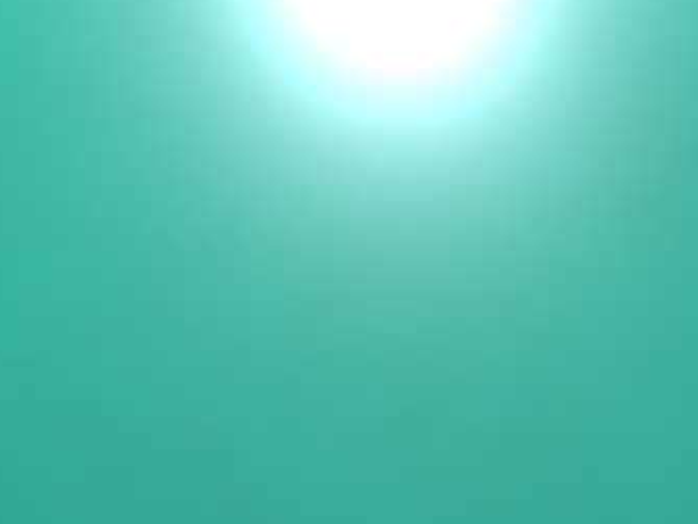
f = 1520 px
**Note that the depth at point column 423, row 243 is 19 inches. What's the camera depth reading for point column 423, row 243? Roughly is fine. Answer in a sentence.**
Relative to the camera, point column 423, row 243 sits at a depth of 19 inches.

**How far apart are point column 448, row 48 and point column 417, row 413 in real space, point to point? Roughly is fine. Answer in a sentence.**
A straight line from point column 448, row 48 to point column 417, row 413 would be 5 inches long.

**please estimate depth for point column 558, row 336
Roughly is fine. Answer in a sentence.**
Along the camera's viewing axis, point column 558, row 336 is 18 inches out.

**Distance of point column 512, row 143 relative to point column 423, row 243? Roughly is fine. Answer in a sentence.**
Taking depth into account, point column 423, row 243 and point column 512, row 143 are 2 inches apart.

